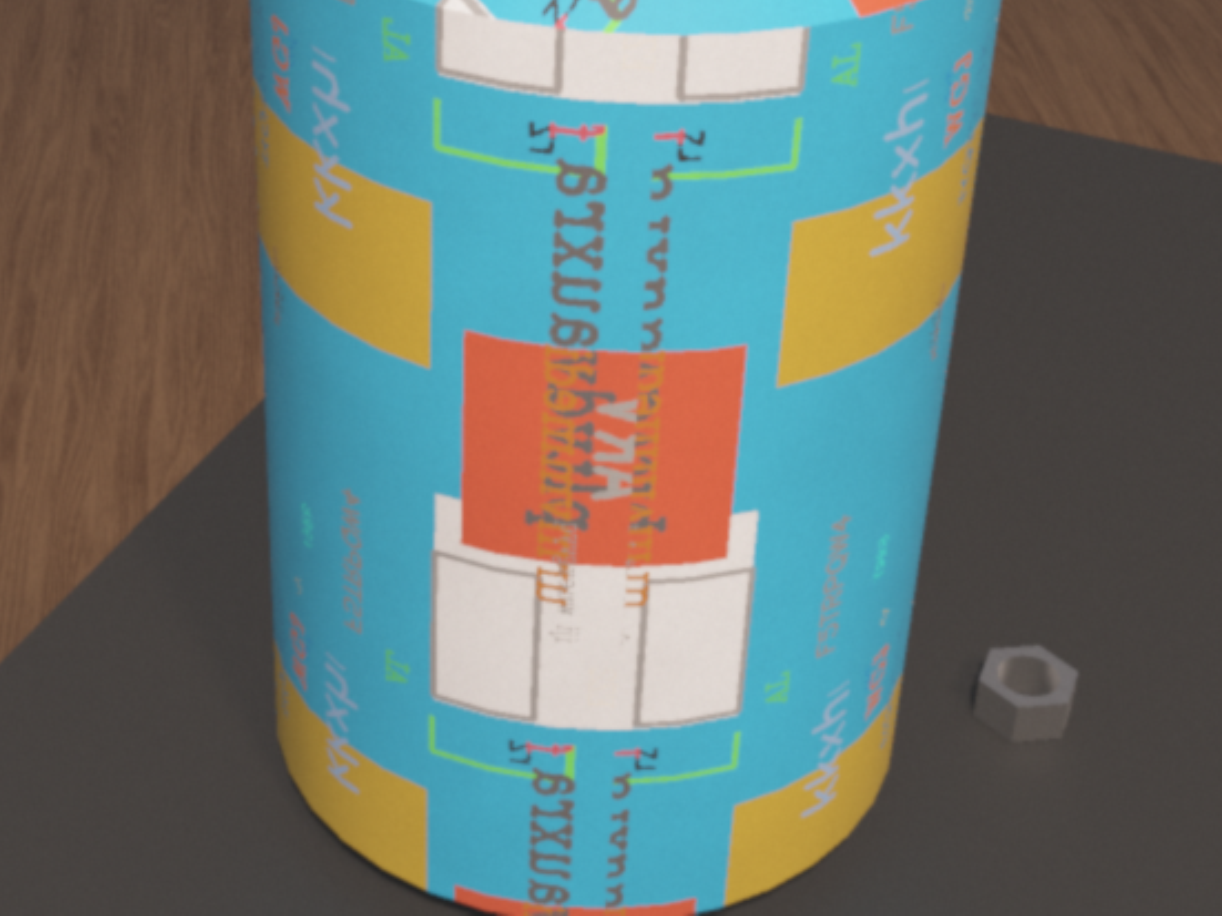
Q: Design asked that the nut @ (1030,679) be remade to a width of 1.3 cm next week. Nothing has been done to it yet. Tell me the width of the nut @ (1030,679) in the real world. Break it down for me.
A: Distance from the camera ≈ 34.0 cm
Opposite edges: (978, 684), (1069, 702)
Apparent size = √((1069 - 978)² + (702 - 684)²) = 93 px
Focal length ≈ 2400 px
True size = distance from the camera × apparent size / focal length = 34.0 × 93 / 2400 = 1.3 cm
